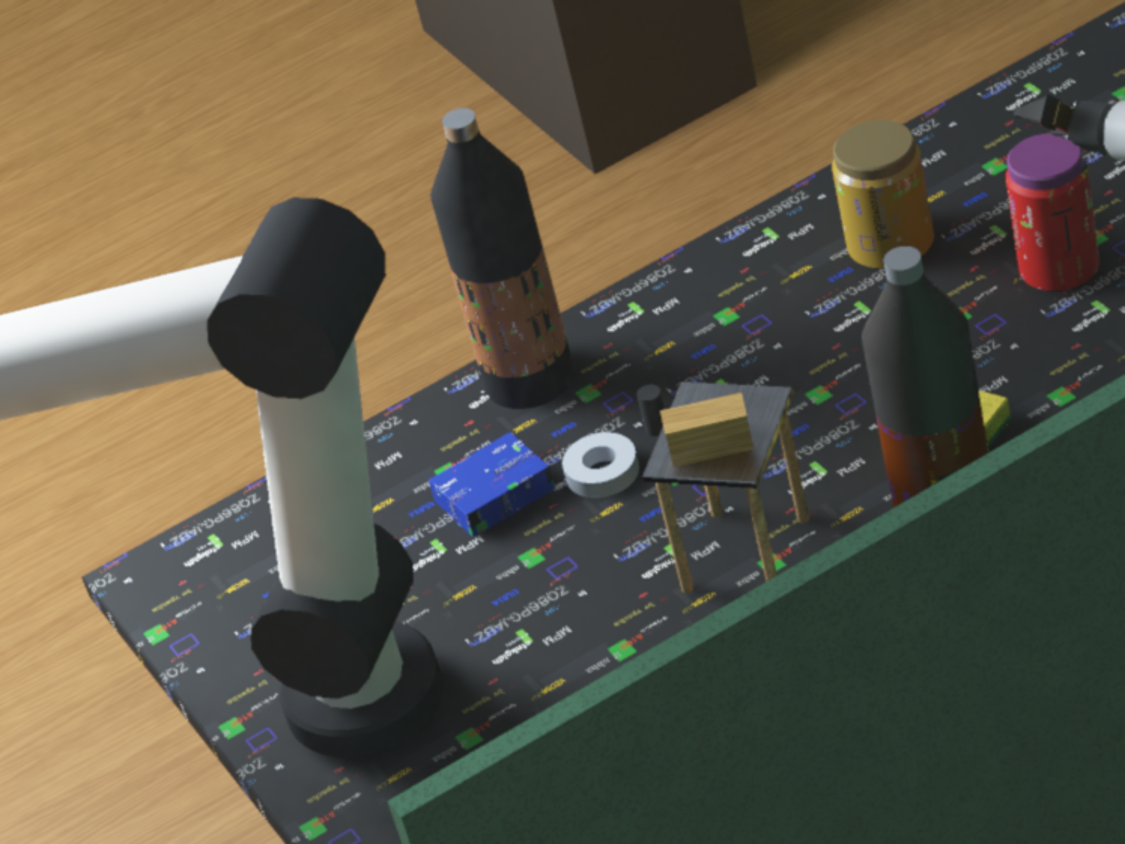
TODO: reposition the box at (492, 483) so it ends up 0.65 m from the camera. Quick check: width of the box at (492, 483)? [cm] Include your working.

Distance ≈ 320.5 cm
Edges: (446, 510), (537, 457)
Size in the image = √((537 − 446)² + (510 − 457)²) = 105 px
Focal length ≈ 3500 px
Real size = distance × size in the image / focal length = 320.5 × 105 / 3500 = 9.6 cm
